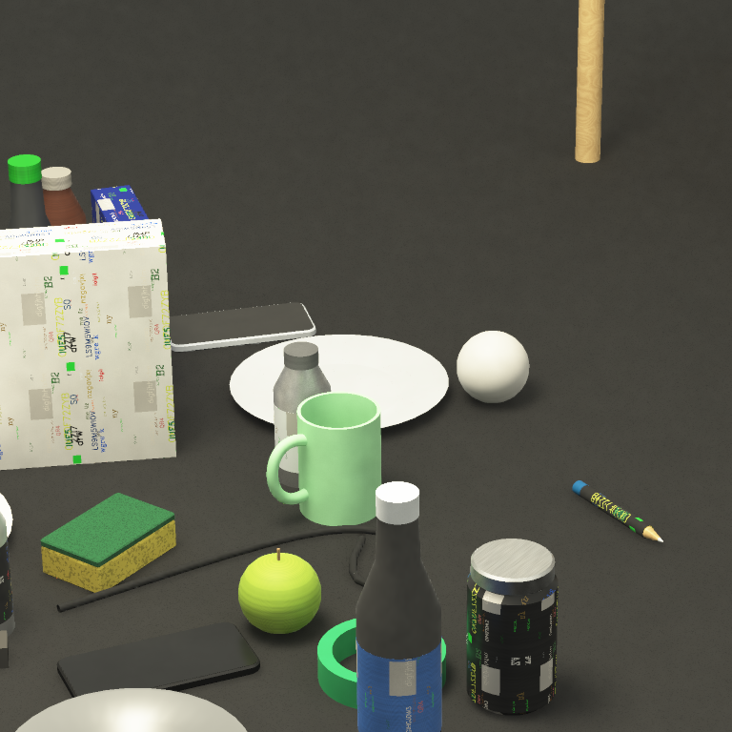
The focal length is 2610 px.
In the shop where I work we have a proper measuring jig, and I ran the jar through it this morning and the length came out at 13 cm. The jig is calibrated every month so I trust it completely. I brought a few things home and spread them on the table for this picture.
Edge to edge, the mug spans 10 cm.
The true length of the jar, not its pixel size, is 13 cm.
